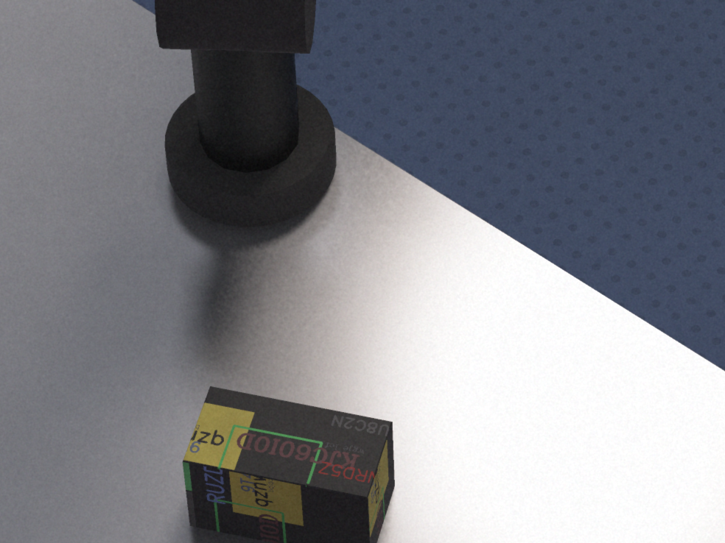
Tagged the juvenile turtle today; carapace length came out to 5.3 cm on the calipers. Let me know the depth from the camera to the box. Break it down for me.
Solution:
True size ≈ 15.0 cm
Opposite edges: (186, 452), (392, 494)
Size in pixels = √((392 − 186)² + (494 − 452)²) = 210 px
Focal length ≈ 3510 px
Depth = focal length × true size / size in pixels = 3510 × 15.0 / 210 = 250.7 cm
